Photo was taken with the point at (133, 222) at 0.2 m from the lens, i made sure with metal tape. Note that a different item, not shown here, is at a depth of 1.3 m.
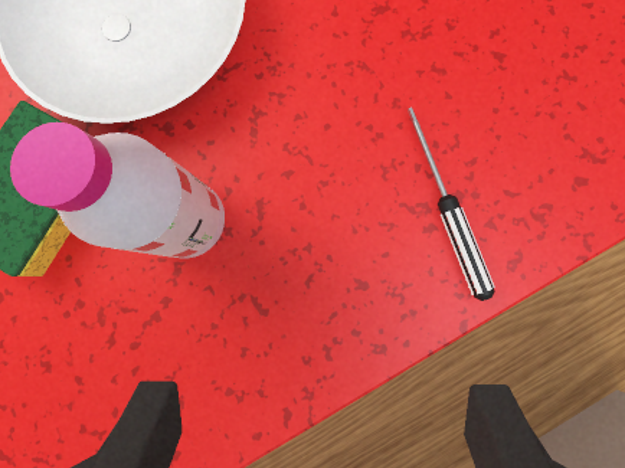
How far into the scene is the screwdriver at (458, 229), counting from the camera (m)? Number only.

0.294

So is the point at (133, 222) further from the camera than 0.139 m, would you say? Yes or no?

Yes.

